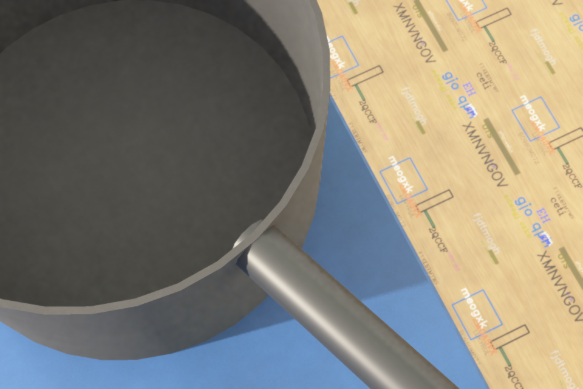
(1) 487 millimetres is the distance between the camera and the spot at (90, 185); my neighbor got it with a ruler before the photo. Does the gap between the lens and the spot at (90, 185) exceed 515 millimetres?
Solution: No.
